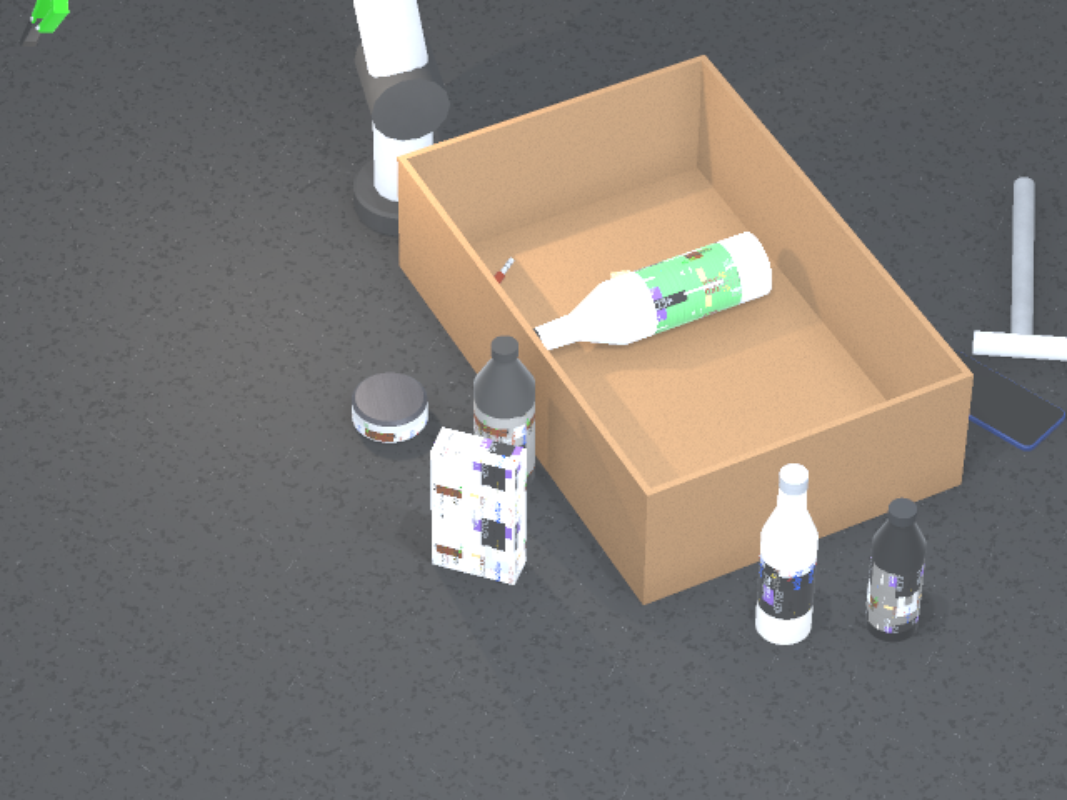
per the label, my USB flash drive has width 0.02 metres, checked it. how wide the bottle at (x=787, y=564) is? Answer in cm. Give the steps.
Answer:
Depth ≈ 429.5 cm
Opposite edges: (761, 552), (816, 556)
Span in the image = √((816 - 761)² + (556 - 552)²) = 55 px
Focal length ≈ 4110 px
True span = depth × span in the image / focal length = 429.5 × 55 / 4110 = 5.7 cm
